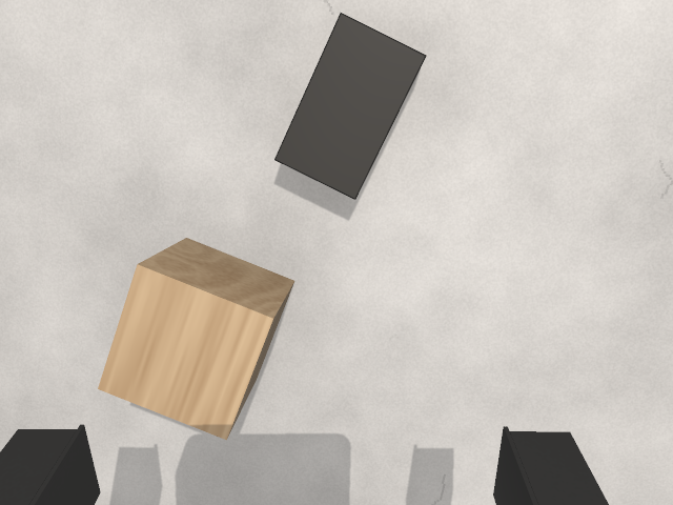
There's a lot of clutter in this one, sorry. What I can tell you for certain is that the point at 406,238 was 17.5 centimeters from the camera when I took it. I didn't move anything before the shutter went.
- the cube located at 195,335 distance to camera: 14.6 centimeters
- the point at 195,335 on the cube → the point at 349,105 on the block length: 7.5 centimeters
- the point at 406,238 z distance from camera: 17.5 centimeters
